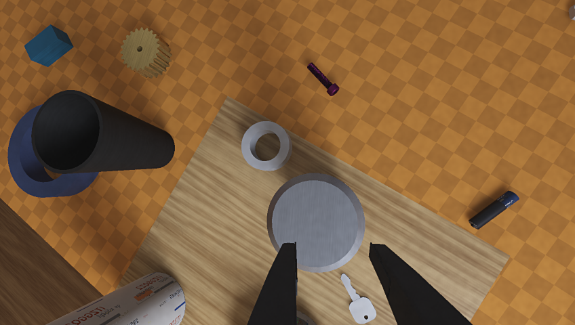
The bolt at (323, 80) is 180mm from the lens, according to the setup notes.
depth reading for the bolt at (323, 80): 180mm
